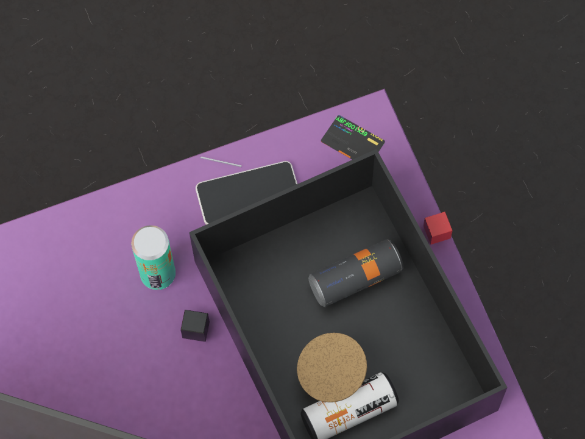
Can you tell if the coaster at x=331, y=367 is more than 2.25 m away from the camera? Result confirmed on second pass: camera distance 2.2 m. Nope
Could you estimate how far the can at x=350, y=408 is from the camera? 2.18 m from the camera.
